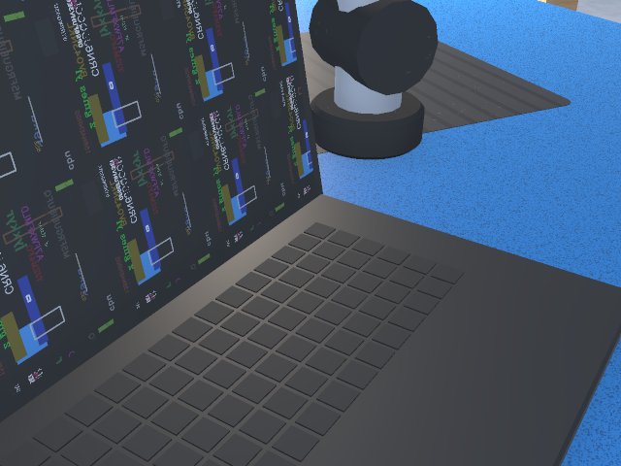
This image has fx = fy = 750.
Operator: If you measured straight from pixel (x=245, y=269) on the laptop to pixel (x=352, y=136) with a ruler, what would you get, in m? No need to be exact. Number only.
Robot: 0.21
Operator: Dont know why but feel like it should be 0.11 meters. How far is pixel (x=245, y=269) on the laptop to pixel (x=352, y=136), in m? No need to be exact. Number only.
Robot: 0.21
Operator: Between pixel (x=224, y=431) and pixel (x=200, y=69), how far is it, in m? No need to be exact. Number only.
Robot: 0.21
